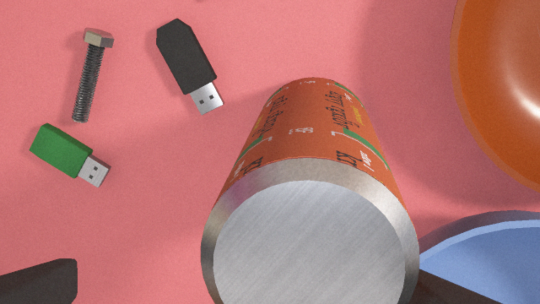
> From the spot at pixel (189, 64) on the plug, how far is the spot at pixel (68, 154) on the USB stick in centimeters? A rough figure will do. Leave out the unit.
8
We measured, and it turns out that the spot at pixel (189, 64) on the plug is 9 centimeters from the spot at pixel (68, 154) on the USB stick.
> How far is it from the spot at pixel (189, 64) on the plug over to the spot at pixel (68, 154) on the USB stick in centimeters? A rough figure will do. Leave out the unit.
9
